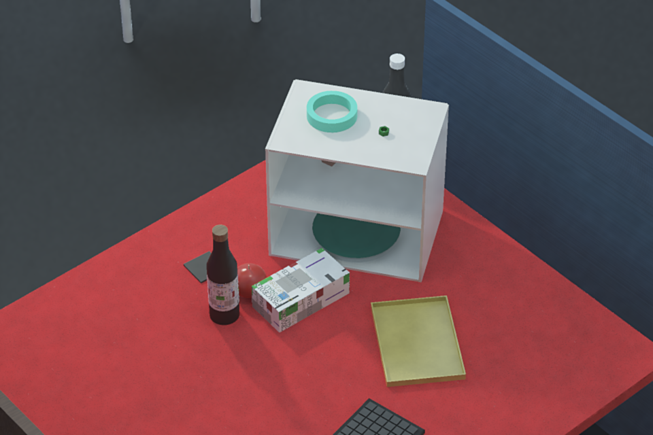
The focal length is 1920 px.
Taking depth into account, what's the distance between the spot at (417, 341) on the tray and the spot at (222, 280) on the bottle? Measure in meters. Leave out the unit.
0.4
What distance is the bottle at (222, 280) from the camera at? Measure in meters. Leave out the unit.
3.7
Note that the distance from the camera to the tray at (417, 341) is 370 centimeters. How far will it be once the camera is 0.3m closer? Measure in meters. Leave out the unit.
3.4
